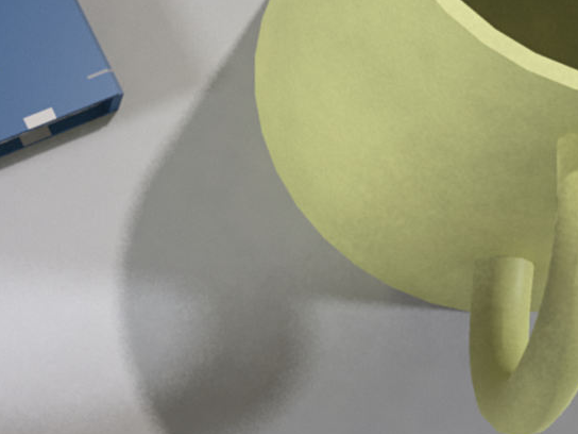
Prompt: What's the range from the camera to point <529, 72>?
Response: About 486mm.

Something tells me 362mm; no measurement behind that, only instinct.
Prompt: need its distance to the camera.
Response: About 486mm.

